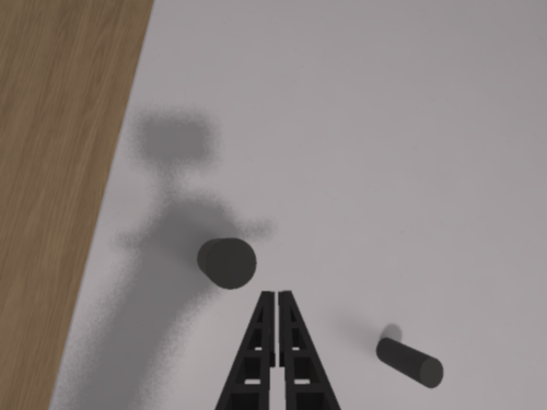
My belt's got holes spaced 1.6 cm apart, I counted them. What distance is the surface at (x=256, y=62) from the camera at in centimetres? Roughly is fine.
34 cm
